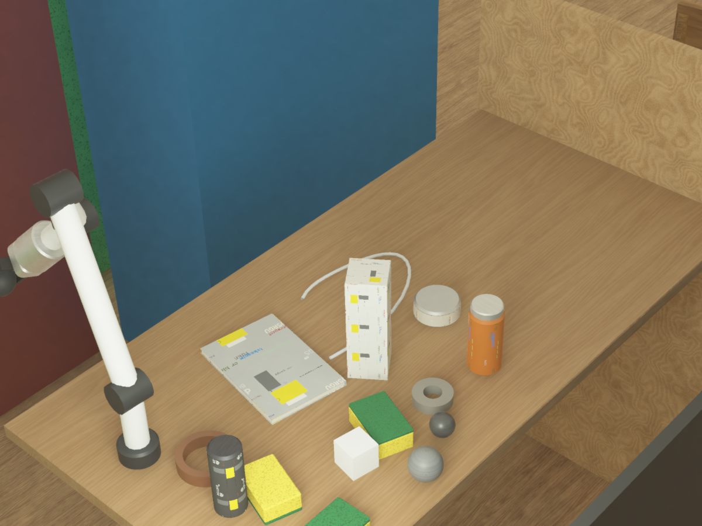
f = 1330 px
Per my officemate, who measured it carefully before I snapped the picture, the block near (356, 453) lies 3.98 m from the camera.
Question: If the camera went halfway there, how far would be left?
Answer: That would be 1.99 m.

